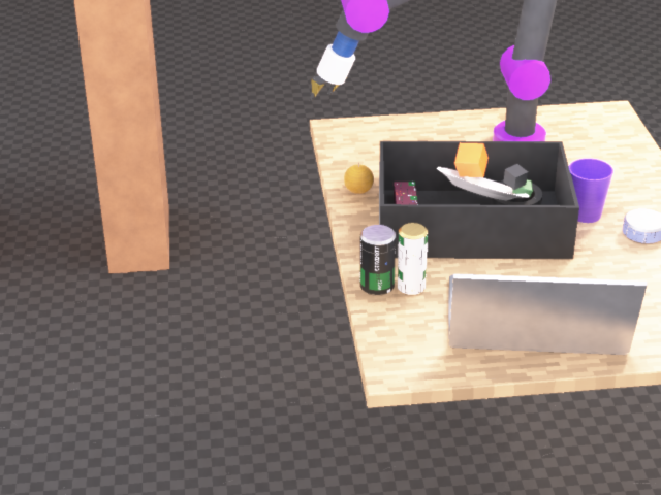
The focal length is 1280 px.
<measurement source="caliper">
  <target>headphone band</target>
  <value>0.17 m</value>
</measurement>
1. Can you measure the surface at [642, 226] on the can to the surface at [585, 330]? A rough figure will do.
Around 0.4 m.
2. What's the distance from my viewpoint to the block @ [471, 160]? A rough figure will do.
It's about 2.6 m away.
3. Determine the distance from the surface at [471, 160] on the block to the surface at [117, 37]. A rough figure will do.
They're about 1.3 m apart.
